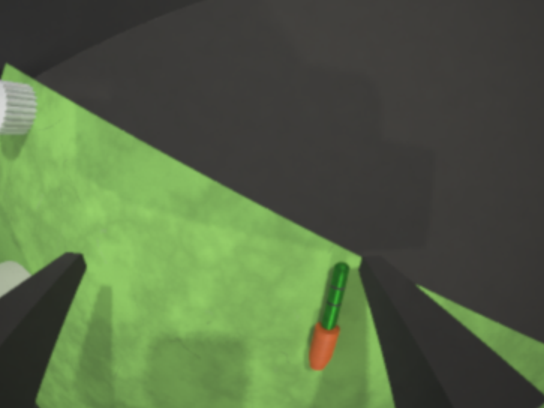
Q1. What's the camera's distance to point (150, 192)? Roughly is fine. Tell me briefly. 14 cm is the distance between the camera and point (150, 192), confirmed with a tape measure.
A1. It's 14 cm away.

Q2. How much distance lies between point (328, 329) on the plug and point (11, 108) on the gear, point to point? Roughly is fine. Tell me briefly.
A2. It comes to 20 cm.

